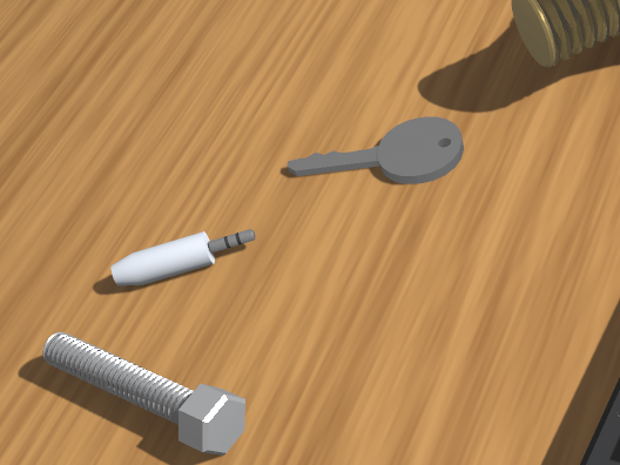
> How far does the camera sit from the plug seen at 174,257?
14.2 in
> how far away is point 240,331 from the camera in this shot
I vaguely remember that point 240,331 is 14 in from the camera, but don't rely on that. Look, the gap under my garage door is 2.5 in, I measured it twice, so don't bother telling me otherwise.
13.5 in
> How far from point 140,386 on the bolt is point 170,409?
0.5 in
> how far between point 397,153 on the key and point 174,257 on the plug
2.9 in
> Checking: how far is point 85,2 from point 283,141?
5.3 in
